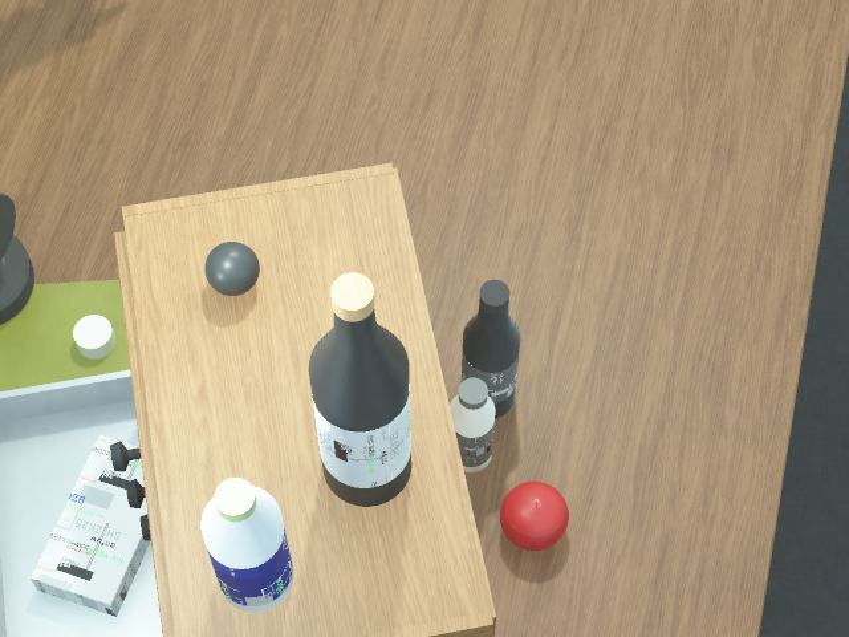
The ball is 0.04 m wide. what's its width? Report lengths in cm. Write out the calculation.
True size ≈ 4.0 cm, as given
No estimate is needed, so the answer is 4.0 cm.
